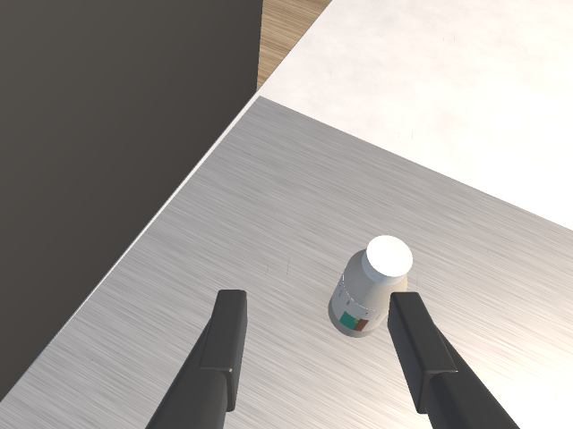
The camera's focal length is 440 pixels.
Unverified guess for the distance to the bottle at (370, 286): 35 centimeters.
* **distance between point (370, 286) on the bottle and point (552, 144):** 36 centimeters
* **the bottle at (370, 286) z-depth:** 29 centimeters
